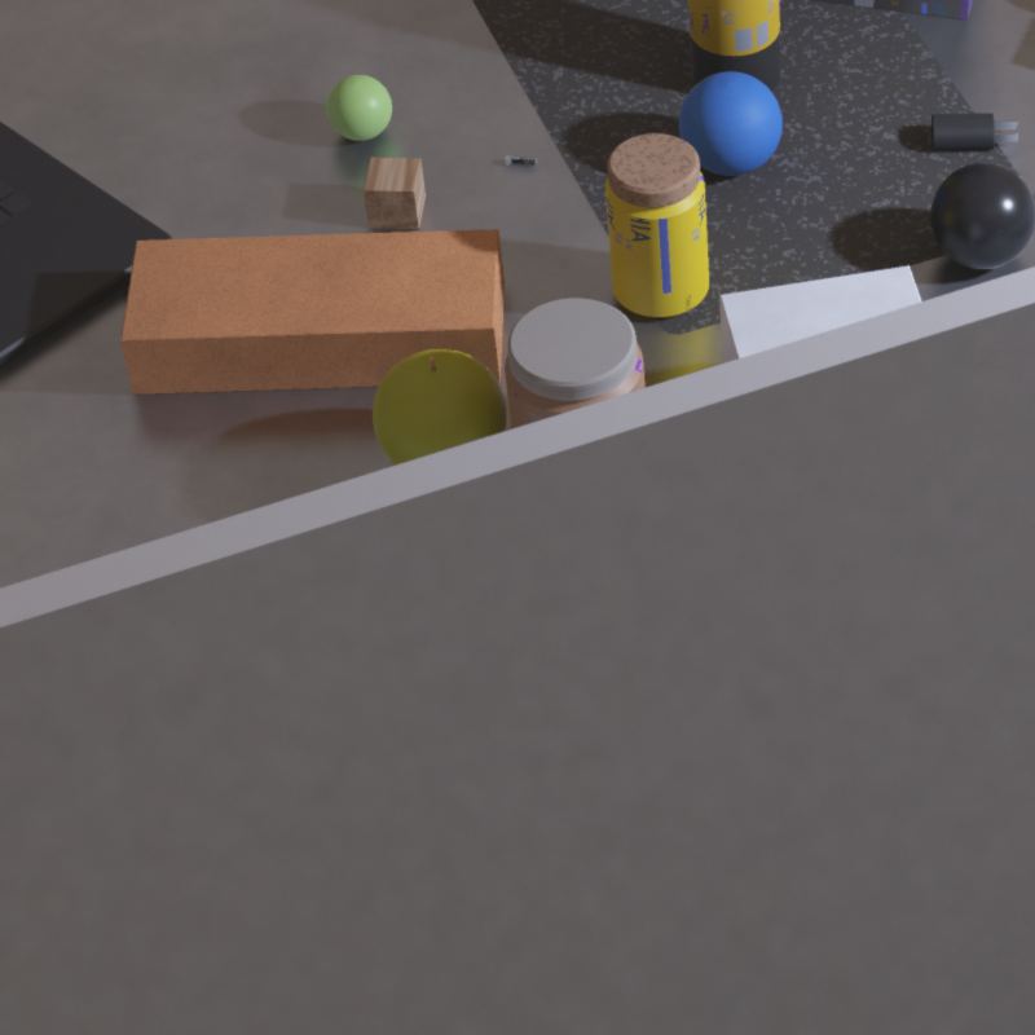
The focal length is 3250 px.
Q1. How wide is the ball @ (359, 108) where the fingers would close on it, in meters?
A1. About 0.04 metres.

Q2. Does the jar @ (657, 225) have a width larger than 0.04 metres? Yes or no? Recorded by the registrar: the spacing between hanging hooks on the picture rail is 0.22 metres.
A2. Yes.

